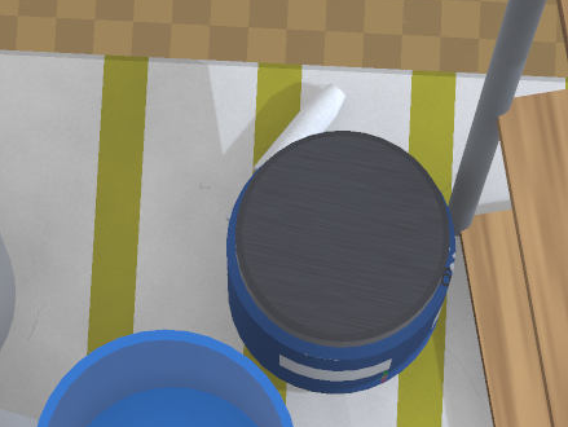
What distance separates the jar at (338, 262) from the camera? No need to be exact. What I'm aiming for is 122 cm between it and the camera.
Approximately 105 cm.
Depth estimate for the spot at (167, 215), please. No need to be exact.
Approximately 115 cm.
